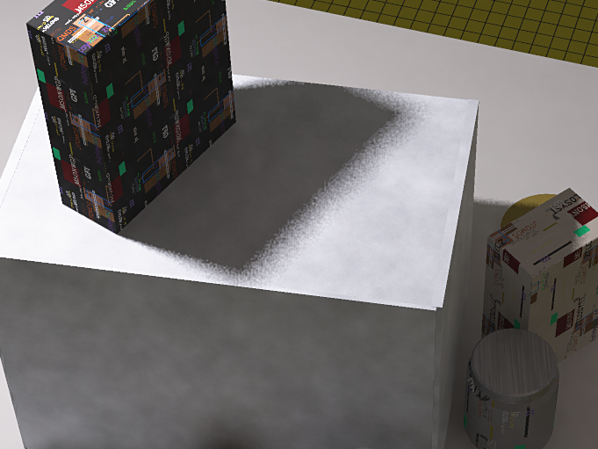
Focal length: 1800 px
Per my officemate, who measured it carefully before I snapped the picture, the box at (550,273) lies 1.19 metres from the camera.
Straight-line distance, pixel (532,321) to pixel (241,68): 0.4 metres.
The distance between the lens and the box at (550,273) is 1.19 metres.
